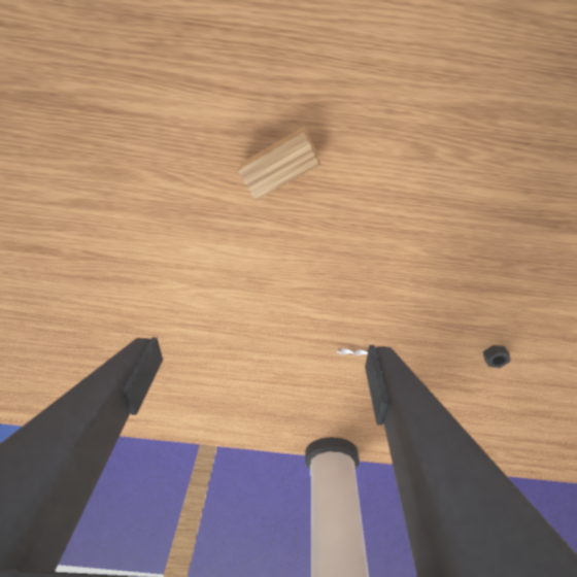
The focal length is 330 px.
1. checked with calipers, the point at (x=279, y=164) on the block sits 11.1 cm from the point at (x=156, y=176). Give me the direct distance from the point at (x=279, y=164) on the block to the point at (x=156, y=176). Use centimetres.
11.1
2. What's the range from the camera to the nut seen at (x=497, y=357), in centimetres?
37.7
